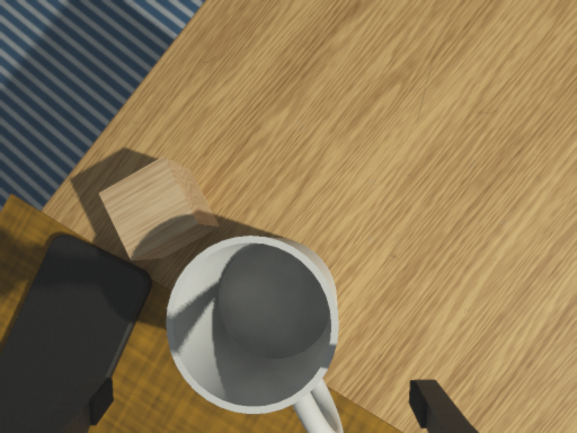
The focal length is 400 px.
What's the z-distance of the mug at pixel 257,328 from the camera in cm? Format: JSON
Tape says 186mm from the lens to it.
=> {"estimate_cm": 18.6}
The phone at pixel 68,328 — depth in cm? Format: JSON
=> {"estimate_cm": 19.3}
